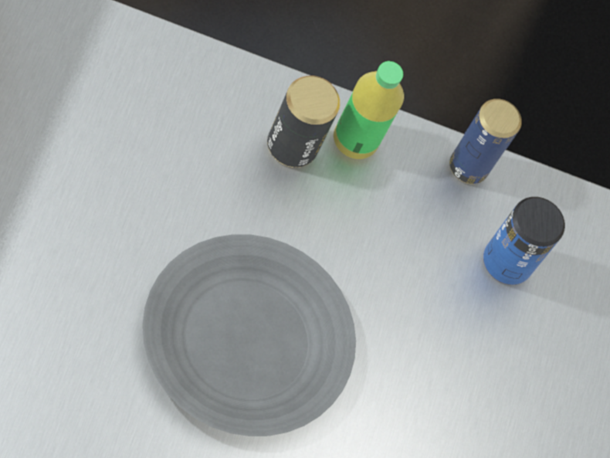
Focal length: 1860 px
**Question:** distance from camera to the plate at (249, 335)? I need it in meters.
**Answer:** approx. 2.19m

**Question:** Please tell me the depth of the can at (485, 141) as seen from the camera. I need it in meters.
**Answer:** approx. 2.25m

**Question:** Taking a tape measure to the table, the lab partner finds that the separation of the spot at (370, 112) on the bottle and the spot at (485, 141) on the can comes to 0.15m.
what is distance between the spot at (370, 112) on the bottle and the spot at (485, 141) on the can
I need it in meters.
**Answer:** 0.15m

